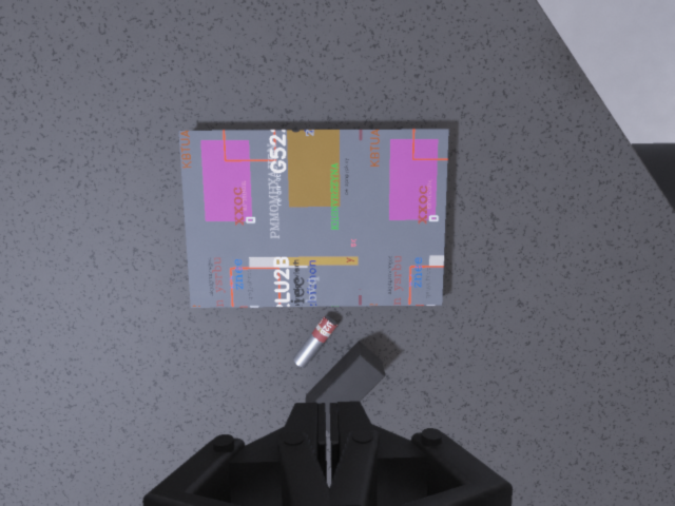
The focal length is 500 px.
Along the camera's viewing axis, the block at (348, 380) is 43.1cm out.
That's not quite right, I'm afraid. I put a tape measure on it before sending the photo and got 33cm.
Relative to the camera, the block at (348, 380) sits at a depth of 33cm.
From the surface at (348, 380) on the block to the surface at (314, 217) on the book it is 11cm.
